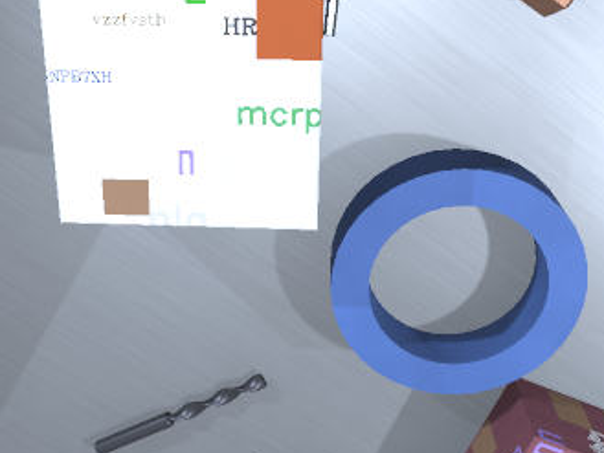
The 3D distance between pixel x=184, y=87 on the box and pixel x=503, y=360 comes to 18.7 centimeters.
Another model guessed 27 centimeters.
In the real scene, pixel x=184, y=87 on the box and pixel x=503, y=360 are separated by 18.7 centimeters, point to point.
